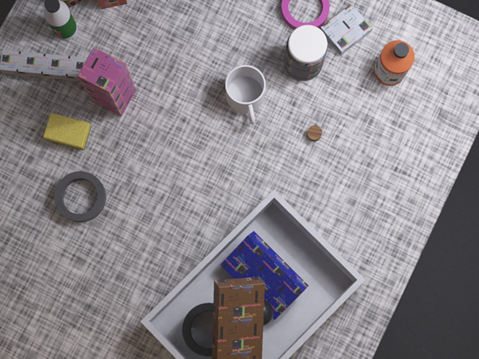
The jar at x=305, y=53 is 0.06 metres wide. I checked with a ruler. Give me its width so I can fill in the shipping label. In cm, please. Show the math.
True size ≈ 6.0 cm (from the question)
No estimate is needed, so the answer is 6.0 cm.
